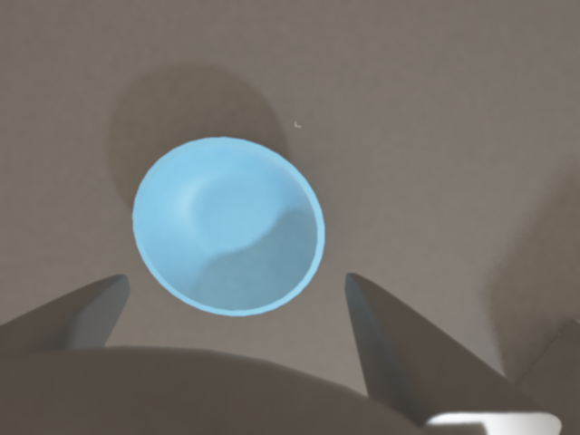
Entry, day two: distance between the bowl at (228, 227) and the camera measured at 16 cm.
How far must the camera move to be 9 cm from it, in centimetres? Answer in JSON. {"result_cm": 7}
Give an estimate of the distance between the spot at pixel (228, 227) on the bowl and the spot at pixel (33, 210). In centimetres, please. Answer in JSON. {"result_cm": 10.2}
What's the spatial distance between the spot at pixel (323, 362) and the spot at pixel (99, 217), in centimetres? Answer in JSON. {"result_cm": 14.8}
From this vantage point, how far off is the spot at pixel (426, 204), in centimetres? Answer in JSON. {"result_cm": 15.5}
